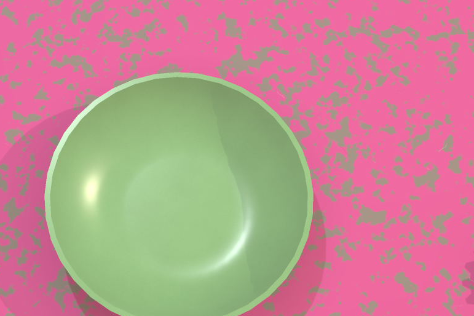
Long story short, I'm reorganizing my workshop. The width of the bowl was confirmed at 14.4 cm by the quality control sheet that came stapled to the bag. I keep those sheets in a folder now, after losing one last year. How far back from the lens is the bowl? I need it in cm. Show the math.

Physical size: about 14.4 cm (from the question)
Endpoints: (86, 292), (271, 108)
Size in the image = sqrt((271 - 86)^2 + (292 - 108)^2) = 261 px
Focal length: about 730 px
Distance = focal length * physical size / size in the image = 730 * 14.4 / 261 = 40.3 cm
